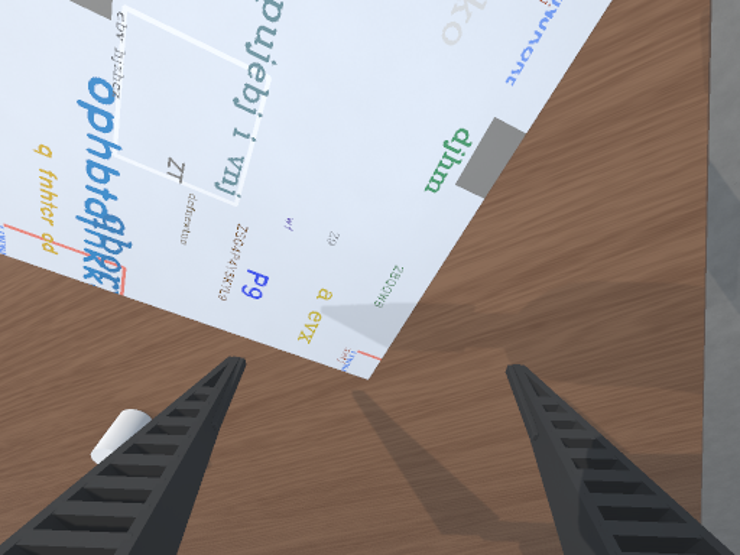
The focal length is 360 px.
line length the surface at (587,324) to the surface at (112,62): 22 cm
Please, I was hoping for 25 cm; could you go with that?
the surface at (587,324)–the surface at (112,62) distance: 22 cm
